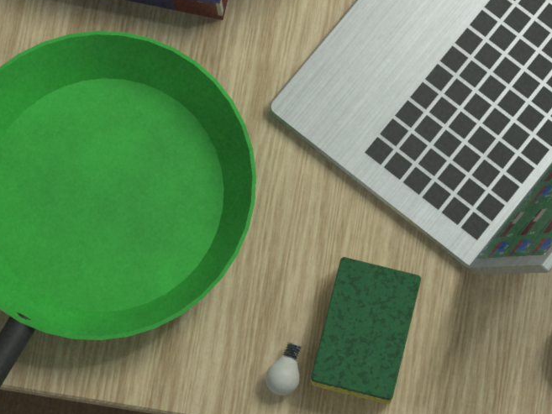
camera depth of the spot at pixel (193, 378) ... 1.4 m
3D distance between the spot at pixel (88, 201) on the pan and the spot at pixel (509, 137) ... 0.3 m
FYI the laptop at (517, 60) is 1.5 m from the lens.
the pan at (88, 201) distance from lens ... 1.5 m
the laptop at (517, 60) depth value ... 1.5 m
